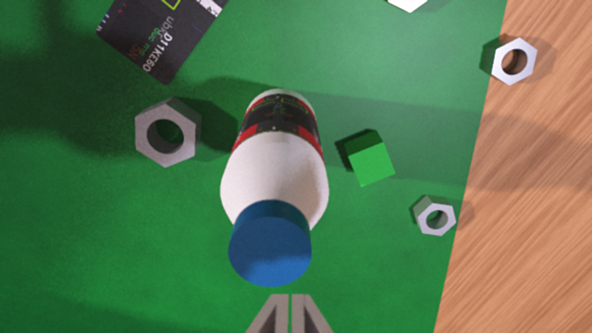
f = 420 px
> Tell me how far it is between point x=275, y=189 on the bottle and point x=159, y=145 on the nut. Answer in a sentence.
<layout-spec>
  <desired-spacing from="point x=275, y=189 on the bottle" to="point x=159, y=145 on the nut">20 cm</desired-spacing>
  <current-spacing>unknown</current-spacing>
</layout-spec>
The segment joining point x=275, y=189 on the bottle and point x=159, y=145 on the nut has a length of 15 cm.
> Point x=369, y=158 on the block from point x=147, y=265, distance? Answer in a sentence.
Between point x=369, y=158 on the block and point x=147, y=265, the distance is 19.8 cm.
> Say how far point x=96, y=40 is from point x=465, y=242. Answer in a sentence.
The segment joining point x=96, y=40 and point x=465, y=242 has a length of 30.5 cm.
